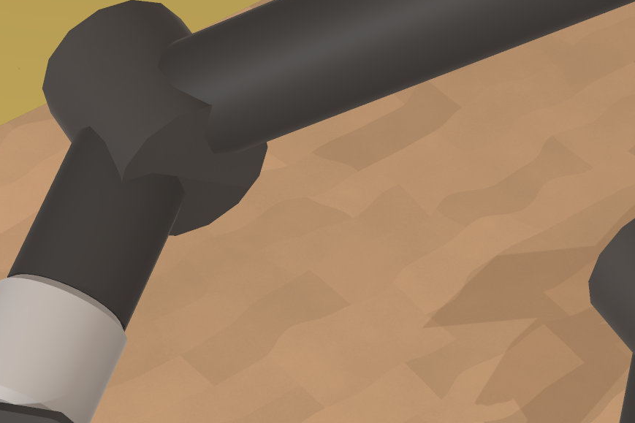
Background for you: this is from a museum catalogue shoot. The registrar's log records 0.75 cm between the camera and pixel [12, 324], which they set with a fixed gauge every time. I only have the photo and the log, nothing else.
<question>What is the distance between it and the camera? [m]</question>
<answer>I think there's been a mix-up: it looks like 0.747 m, not 0.75 cm.</answer>
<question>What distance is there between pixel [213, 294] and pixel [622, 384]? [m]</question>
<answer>roughly 0.167 m</answer>
